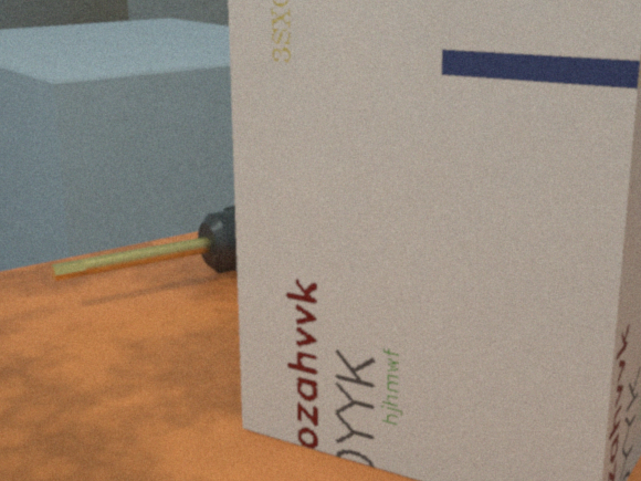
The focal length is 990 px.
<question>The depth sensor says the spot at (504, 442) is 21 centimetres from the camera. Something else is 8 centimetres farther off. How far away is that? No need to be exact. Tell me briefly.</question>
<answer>It works out to 29 centimetres.</answer>
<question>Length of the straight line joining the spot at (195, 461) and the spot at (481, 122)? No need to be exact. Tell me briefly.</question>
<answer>Straight line: 10 centimetres.</answer>
